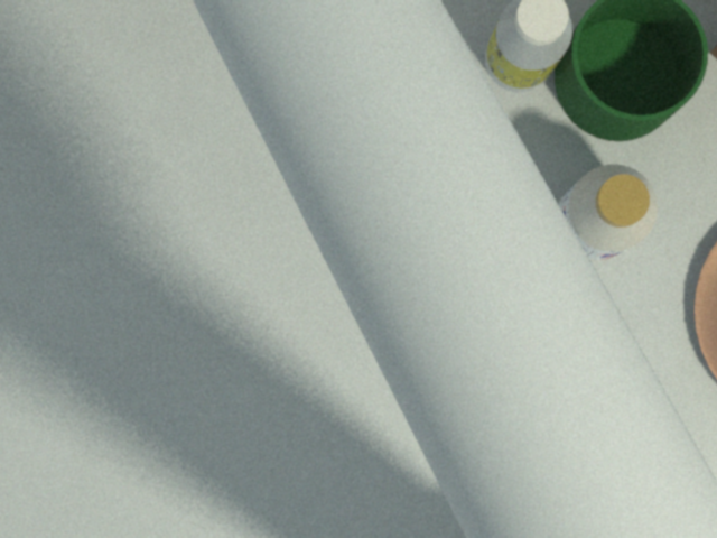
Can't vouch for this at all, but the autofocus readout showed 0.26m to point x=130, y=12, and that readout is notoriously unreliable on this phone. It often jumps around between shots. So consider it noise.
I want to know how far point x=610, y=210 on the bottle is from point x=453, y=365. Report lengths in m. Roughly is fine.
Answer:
0.53m
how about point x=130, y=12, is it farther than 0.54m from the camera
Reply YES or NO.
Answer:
YES
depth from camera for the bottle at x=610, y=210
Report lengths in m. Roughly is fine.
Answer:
1.06m
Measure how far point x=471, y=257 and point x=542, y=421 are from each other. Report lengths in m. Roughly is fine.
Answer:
0.06m
